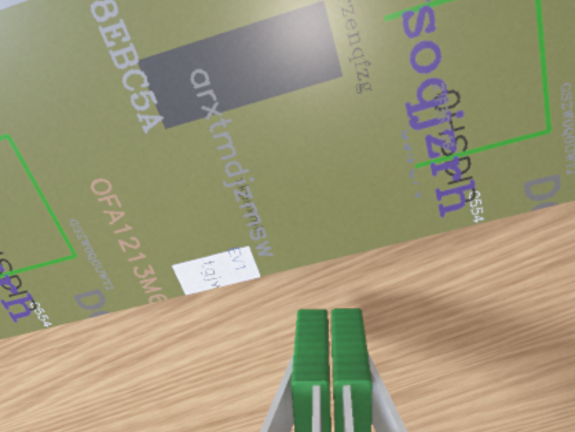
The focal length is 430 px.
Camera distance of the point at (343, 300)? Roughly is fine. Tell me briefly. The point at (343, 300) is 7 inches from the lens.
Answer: 7 inches, going by the figure you gave.
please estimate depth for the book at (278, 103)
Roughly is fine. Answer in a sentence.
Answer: It's 5 inches away.
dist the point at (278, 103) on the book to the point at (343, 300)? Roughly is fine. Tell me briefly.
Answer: Straight line: 4 inches.
